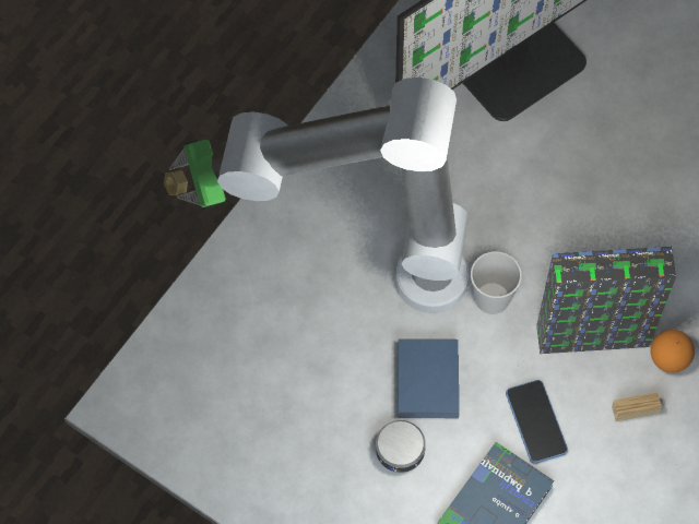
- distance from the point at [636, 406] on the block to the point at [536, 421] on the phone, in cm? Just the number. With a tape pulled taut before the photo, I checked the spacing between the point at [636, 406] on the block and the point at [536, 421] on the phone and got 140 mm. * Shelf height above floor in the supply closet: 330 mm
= 14
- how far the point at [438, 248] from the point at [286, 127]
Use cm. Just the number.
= 30
